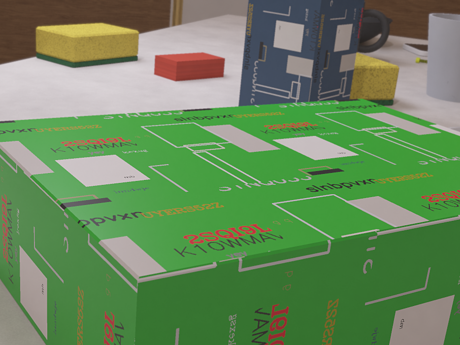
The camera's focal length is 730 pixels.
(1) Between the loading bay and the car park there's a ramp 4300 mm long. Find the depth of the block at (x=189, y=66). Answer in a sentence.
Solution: It's 760 mm away.
